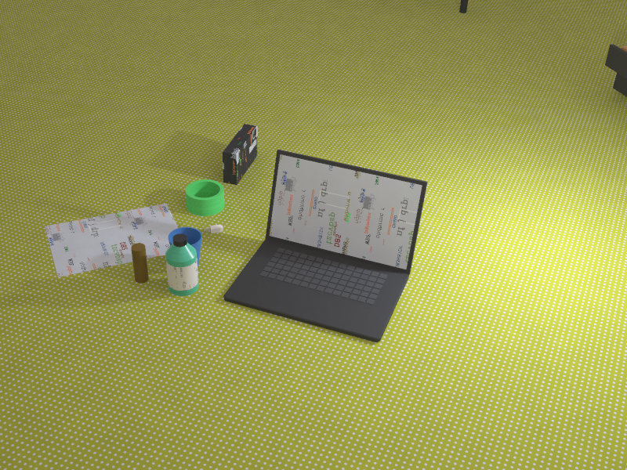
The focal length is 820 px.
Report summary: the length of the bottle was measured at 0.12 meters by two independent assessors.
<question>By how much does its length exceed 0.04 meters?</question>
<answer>0.08 meters</answer>
